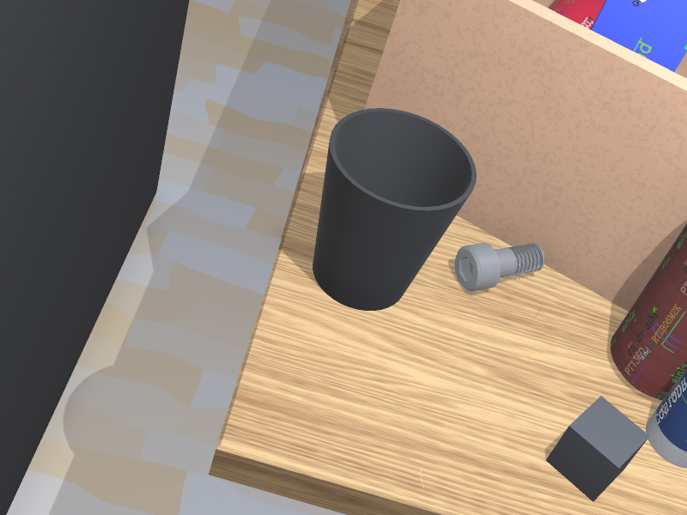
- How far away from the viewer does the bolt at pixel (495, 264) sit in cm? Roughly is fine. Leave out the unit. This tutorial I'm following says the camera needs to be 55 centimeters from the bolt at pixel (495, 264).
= 70
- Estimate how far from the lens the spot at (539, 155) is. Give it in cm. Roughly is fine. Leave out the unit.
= 71
